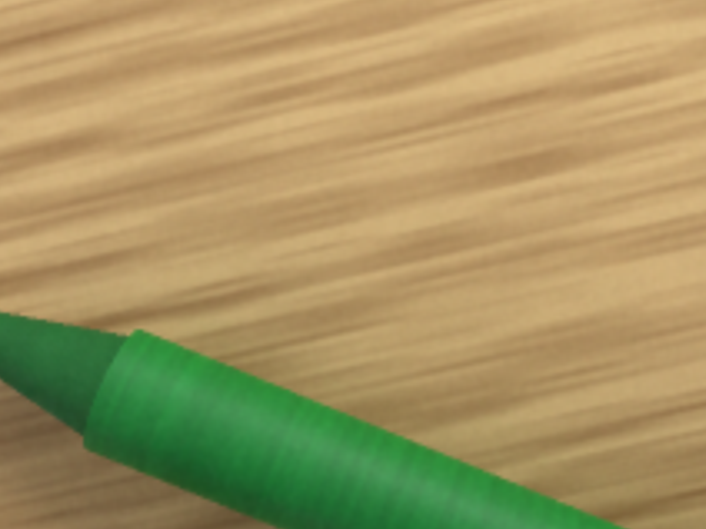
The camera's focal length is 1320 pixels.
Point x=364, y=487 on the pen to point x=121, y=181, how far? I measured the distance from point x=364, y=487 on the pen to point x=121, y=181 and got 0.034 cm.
About 0.034 metres, going by the photo. Is 0.034 cm a typo?
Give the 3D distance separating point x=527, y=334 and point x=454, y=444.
about 0.012 metres
